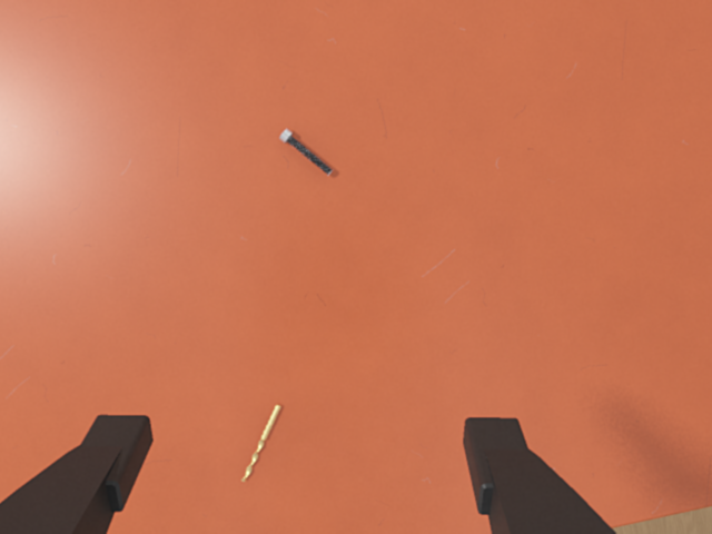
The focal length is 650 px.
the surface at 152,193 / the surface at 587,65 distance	26.2 centimeters
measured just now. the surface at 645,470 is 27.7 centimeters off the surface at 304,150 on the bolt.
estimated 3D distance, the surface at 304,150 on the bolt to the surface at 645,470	27.7 centimeters
